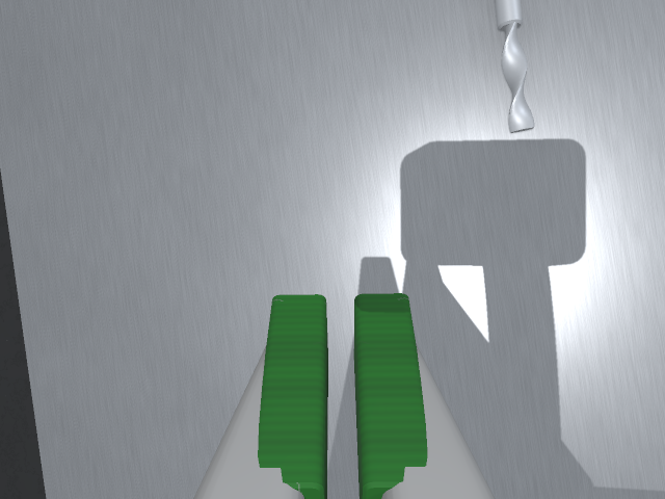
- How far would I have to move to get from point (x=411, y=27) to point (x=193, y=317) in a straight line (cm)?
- 15.7 centimeters
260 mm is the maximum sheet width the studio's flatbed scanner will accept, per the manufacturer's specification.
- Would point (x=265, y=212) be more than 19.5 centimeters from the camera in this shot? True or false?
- True
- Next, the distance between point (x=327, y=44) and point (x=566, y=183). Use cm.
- 11.3 centimeters
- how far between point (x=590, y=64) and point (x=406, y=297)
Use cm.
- 15.9 centimeters
